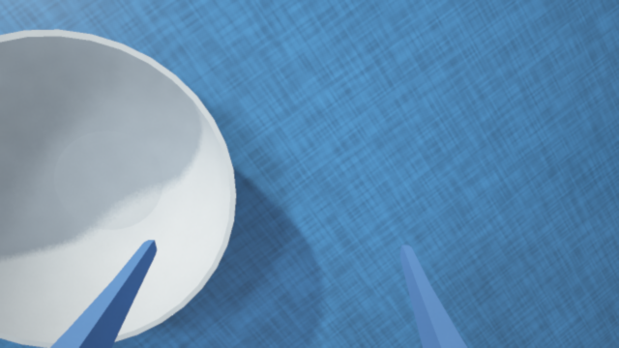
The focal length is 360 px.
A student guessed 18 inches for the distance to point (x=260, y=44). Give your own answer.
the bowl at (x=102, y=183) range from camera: 9 inches
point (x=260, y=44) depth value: 10 inches
